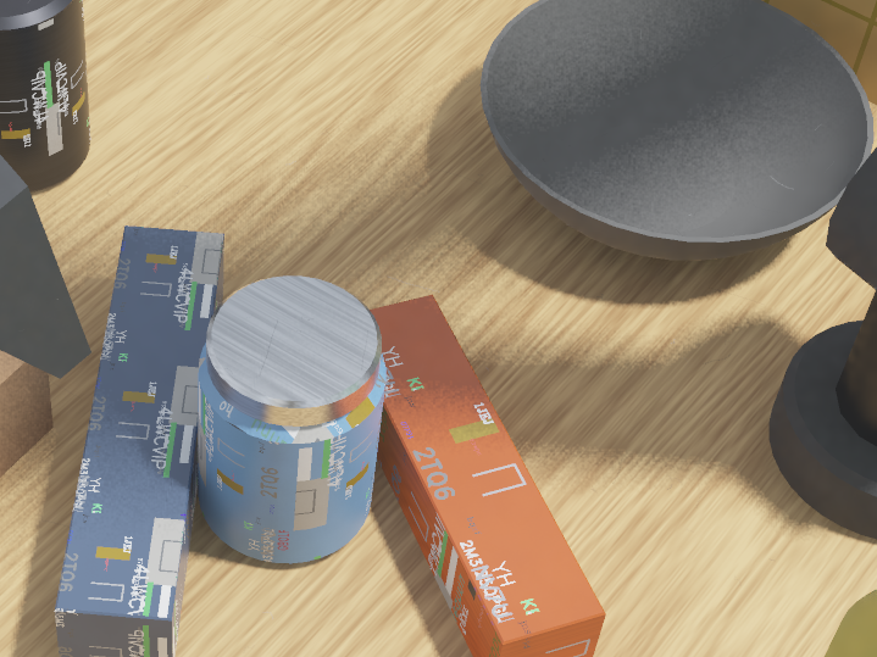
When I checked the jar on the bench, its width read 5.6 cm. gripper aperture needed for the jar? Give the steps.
True size = 5.6 cm (your figure)
No estimate is needed, so the answer is 5.6 cm.
